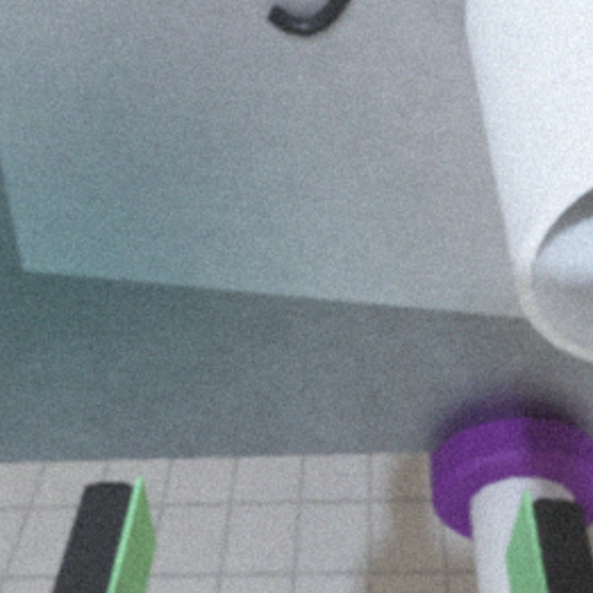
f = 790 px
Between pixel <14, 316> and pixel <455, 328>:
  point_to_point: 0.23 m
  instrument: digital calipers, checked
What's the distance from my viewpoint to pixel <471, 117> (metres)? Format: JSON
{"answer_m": 0.31}

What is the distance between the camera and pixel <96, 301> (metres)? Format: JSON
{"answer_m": 0.42}

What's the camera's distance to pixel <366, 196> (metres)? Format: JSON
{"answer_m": 0.35}

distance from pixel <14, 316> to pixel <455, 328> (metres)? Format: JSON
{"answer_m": 0.23}

